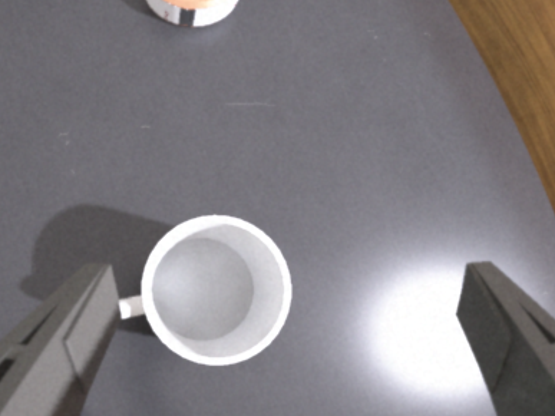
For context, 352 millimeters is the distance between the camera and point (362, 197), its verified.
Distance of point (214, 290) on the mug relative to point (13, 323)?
141 millimeters.
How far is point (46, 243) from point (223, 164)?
136 millimeters.
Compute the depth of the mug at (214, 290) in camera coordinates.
309 millimeters.
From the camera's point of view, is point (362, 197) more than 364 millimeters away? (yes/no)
No.
